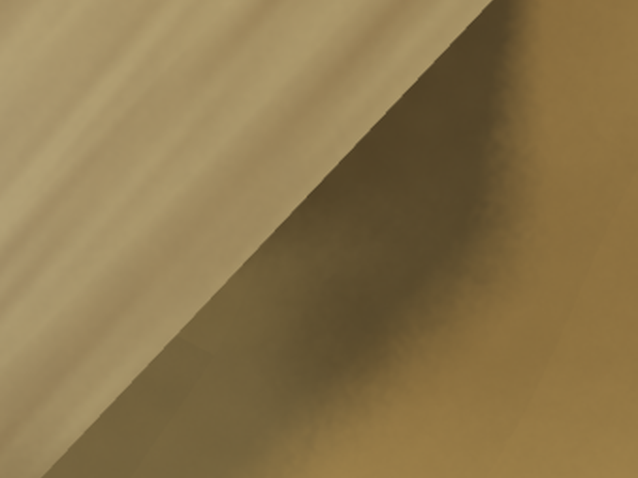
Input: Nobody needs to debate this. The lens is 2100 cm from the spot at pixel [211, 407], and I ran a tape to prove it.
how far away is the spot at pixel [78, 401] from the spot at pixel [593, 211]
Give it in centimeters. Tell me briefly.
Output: ~9.7 cm
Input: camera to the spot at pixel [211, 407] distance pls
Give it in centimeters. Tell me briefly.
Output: Roughly 17.2 cm. The 2100 cm figure must have the wrong number or unit.
